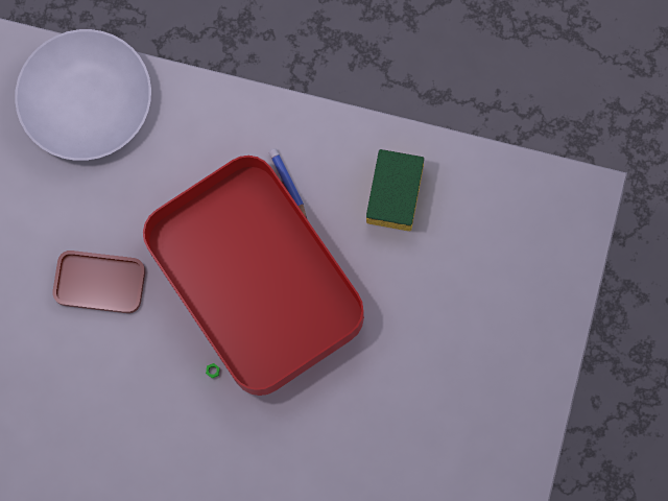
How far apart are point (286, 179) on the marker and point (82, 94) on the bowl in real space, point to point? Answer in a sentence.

As the crow flies, point (286, 179) on the marker to point (82, 94) on the bowl is 0.3 metres.

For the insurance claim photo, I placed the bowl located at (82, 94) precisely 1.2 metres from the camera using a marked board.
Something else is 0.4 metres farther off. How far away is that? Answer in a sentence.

That comes to 1.6 metres.

